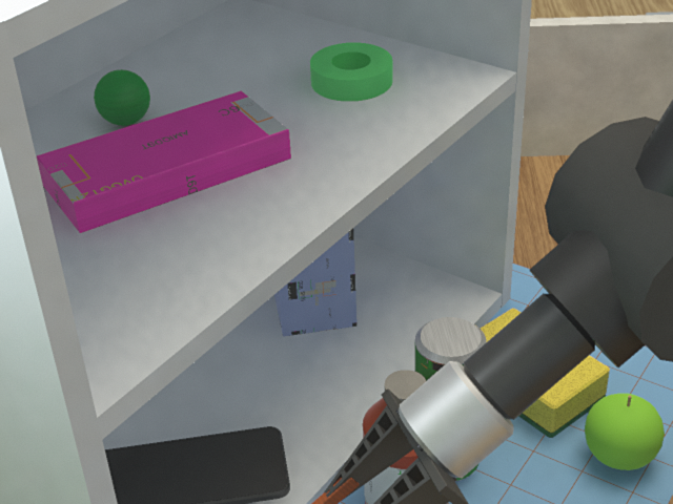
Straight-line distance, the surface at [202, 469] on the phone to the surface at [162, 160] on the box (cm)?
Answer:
That's roughly 25.7 centimetres.
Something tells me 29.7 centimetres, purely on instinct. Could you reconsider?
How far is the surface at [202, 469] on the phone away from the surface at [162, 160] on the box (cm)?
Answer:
25.7 centimetres or so.
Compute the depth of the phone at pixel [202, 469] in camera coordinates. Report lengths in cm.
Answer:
Depth: 86.7 centimetres.
